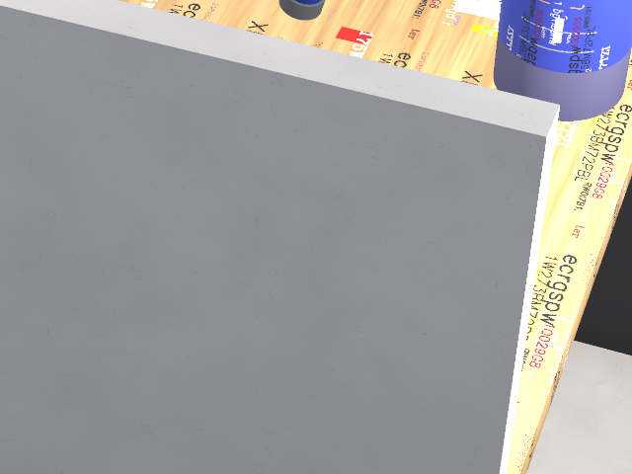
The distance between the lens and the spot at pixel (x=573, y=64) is 121 cm.
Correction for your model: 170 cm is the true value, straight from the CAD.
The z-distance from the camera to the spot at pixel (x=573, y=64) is 170 cm.
